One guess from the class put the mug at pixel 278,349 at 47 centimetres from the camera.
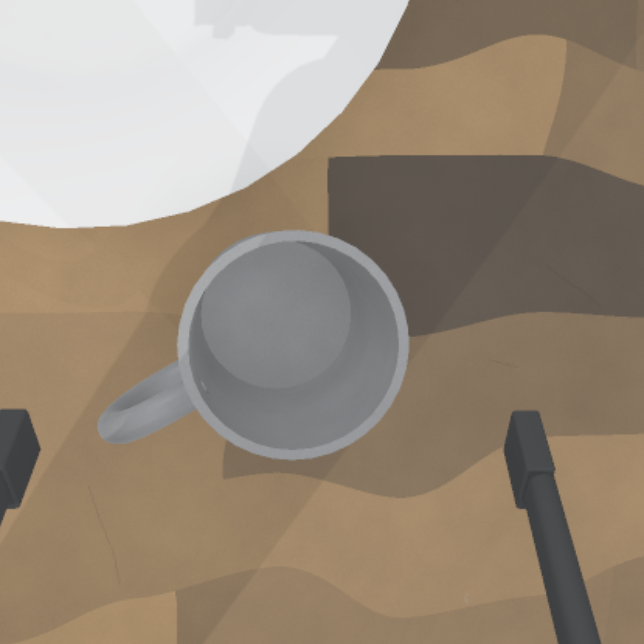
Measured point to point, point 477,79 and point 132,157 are 13.9 centimetres apart.
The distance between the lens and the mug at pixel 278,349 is 31.6 centimetres.
